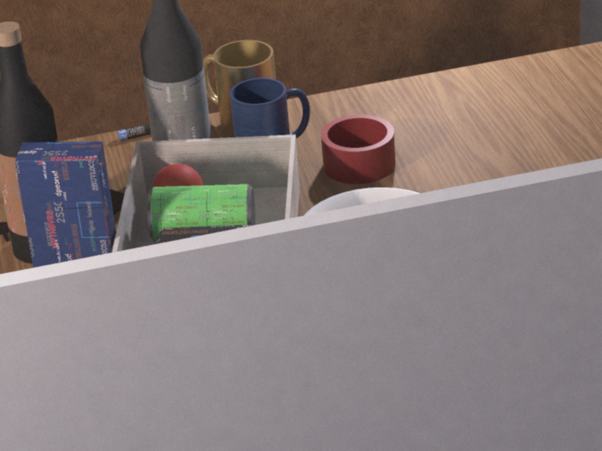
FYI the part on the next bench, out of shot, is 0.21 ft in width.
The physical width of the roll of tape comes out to 0.3 ft.
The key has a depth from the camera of 7.5 ft.
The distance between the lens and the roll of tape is 7.5 ft.
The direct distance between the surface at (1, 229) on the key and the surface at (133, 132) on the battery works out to 0.8 ft.
